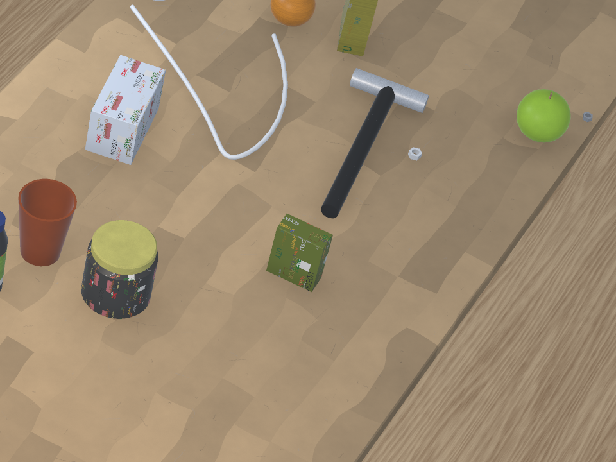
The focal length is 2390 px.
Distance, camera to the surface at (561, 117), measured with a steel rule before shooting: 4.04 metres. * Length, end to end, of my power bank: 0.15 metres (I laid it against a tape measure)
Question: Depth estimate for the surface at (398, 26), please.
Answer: The surface at (398, 26) is at a depth of 4.23 metres.

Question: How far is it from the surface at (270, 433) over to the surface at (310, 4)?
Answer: The vector from the surface at (270, 433) to the surface at (310, 4) has a length of 0.91 metres.

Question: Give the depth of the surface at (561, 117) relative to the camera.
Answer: The distance from the camera to the surface at (561, 117) is 4.04 metres.

